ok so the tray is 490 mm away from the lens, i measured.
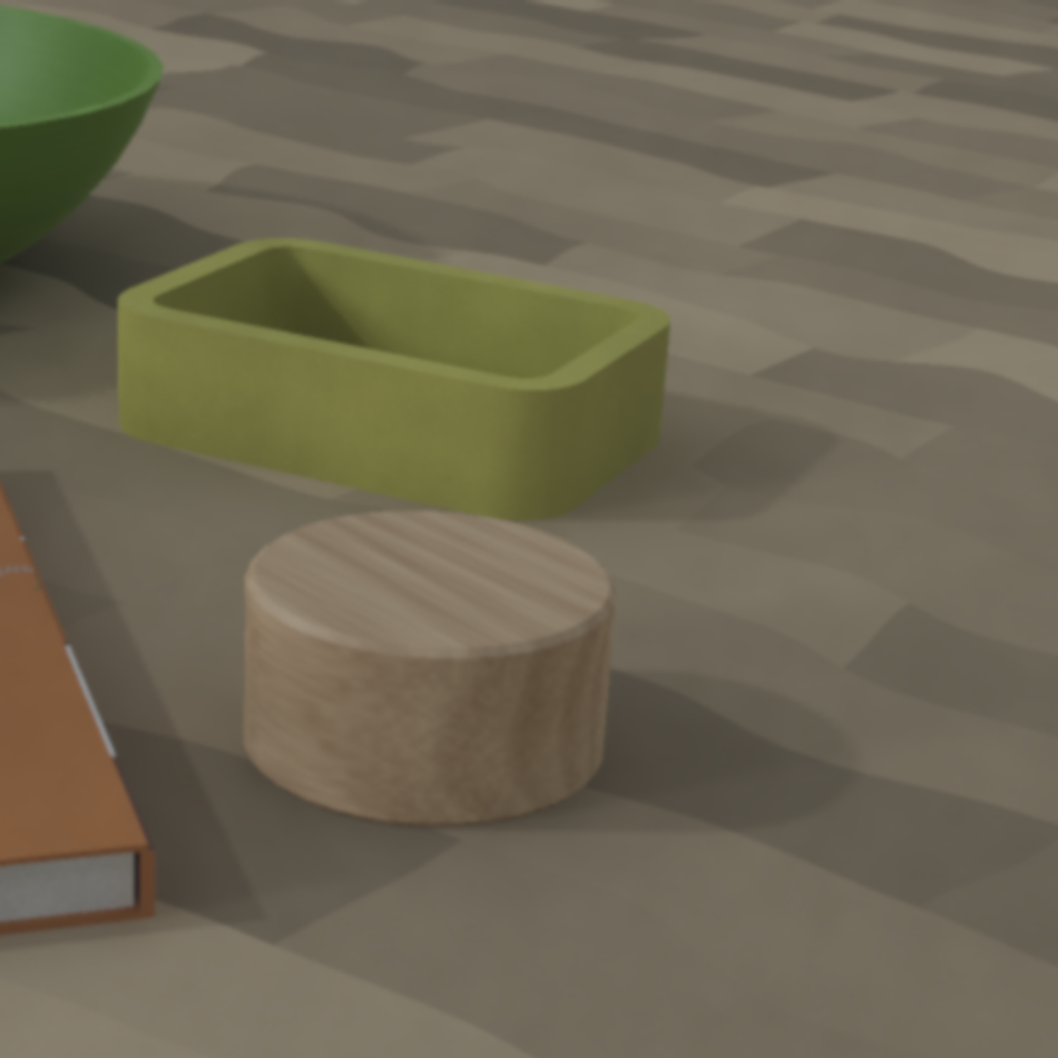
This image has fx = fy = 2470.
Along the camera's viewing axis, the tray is 490 mm out.
